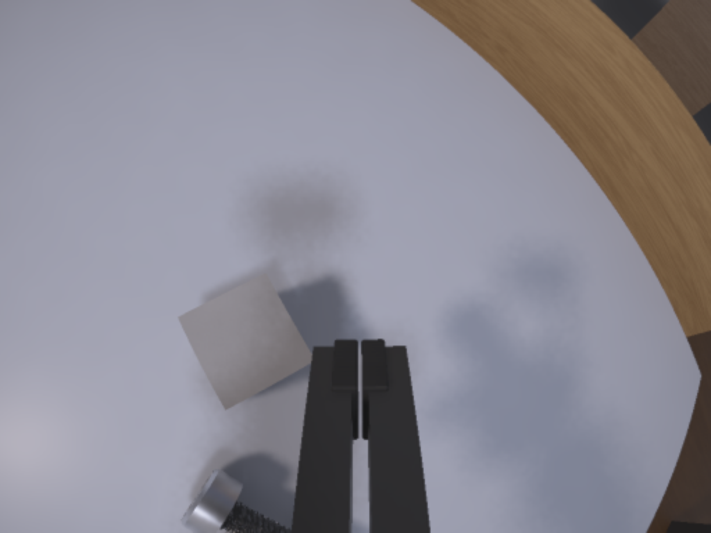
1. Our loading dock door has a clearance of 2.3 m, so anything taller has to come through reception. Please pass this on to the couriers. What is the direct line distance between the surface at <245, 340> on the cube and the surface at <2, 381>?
approx. 0.18 m
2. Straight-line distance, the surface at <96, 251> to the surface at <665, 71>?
approx. 2.941 m
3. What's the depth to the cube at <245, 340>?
approx. 0.144 m
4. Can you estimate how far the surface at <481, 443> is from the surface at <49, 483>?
approx. 0.281 m
